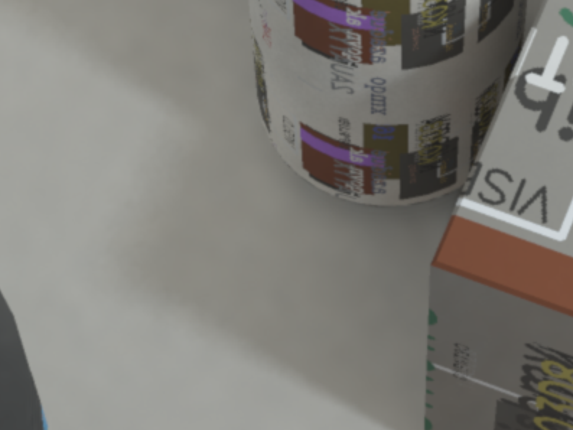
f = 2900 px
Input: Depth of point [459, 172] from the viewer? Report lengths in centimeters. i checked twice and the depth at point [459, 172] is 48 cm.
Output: 48 cm
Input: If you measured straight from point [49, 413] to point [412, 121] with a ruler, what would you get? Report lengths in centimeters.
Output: 7.7 cm
